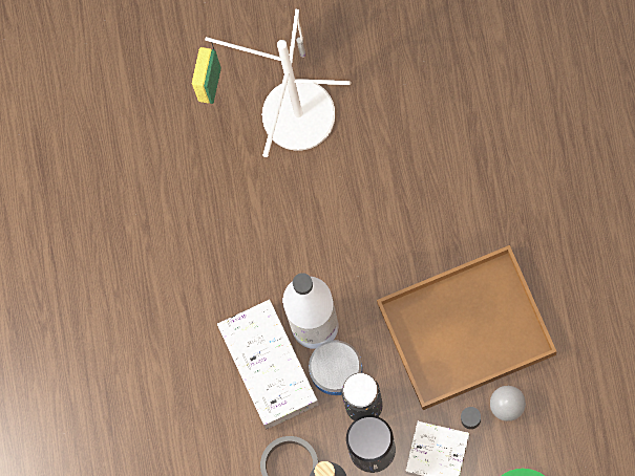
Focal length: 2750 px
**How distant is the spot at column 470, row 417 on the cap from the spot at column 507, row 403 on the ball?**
Around 0.07 m.

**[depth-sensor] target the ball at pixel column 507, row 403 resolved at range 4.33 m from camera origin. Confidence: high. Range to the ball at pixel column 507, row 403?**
According to the information above, 4.33 m.

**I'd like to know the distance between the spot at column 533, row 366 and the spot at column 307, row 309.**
I get 0.42 m.

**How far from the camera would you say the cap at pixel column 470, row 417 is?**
Depth: 4.36 m.

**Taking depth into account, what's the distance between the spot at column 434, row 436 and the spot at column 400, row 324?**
0.2 m

